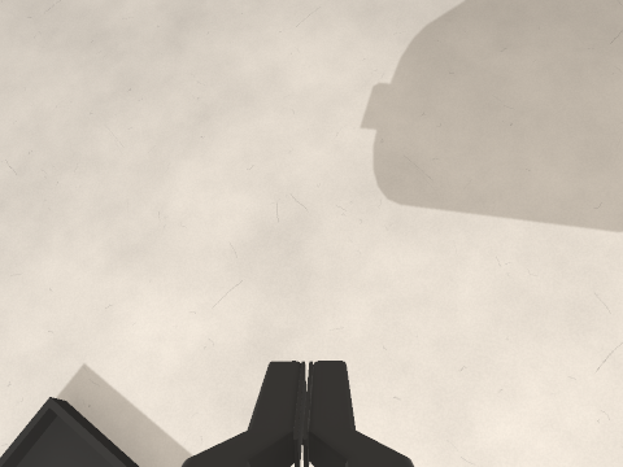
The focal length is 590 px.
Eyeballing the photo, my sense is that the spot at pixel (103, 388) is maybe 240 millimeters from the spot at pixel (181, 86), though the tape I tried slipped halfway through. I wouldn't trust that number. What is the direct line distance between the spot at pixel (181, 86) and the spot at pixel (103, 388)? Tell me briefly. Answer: Approximately 153 millimeters.
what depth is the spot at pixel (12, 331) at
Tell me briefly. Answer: Somewhere near 268 millimeters.
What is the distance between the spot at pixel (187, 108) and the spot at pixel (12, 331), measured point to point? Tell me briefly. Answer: Around 132 millimeters, point to point.
